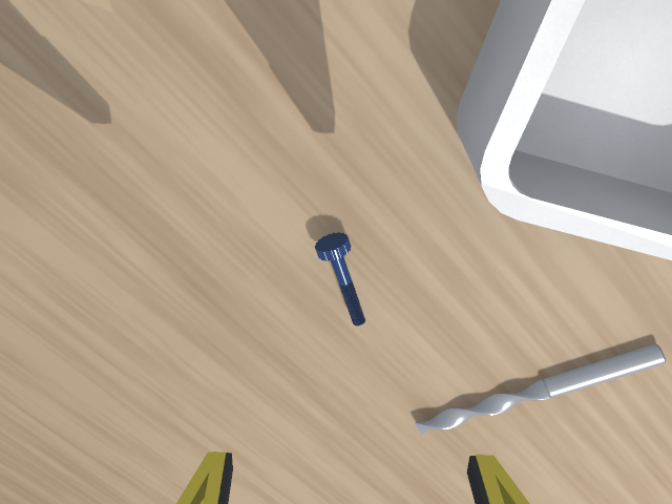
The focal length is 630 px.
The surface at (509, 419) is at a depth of 26.5 centimeters.
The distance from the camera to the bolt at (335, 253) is 21 centimeters.
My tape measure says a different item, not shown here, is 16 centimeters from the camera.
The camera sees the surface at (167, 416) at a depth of 26.7 centimeters.
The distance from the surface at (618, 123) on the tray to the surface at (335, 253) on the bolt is 9.6 centimeters.
